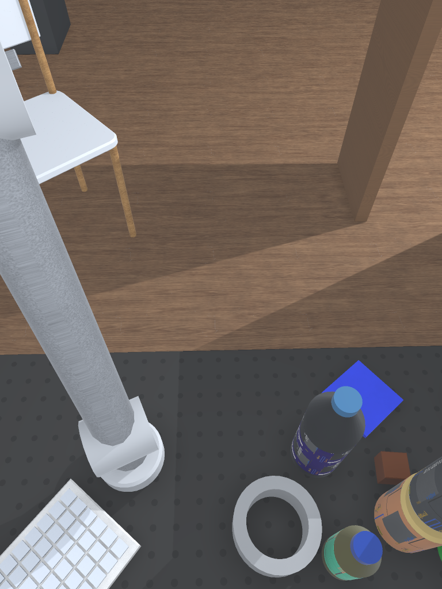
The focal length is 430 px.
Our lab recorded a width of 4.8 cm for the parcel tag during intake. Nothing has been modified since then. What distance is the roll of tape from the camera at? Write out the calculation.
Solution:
True span ≈ 11.0 cm
Opposite edges: (233, 540), (318, 512)
Span in the image = sqrt((318 - 233)^2 + (540 - 512)^2) = 89 px
Depth = focal length * true span / span in the image = 430 * 11.0 / 89 = 53.1 cm
